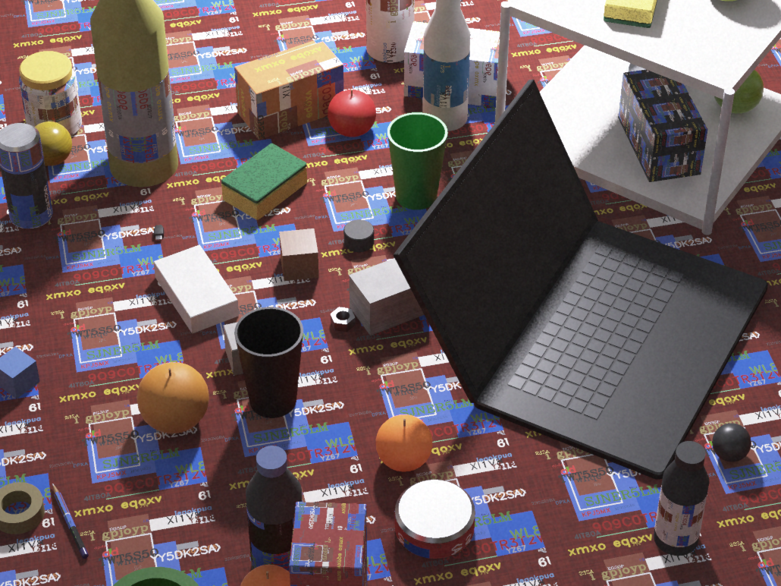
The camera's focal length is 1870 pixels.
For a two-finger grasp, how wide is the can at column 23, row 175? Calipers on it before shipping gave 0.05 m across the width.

0.05 m

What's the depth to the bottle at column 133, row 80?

2.17 m

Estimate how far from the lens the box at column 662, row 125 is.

2.25 m

